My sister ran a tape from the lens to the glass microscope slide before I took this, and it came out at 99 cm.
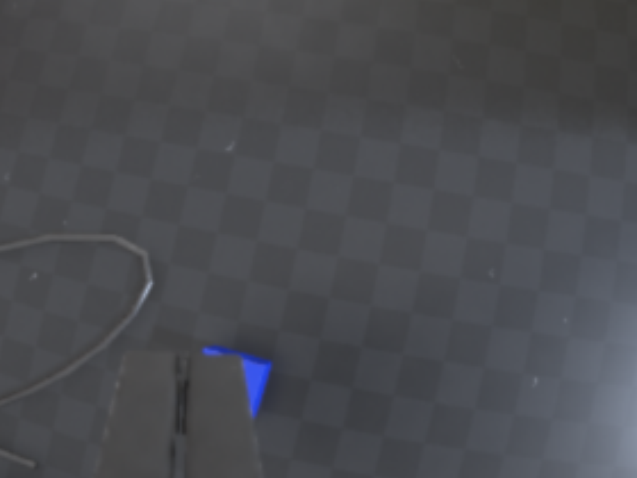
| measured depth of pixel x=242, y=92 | 31 cm. |
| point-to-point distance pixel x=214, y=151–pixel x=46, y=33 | 12 cm. |
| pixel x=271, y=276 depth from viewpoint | 30 cm. |
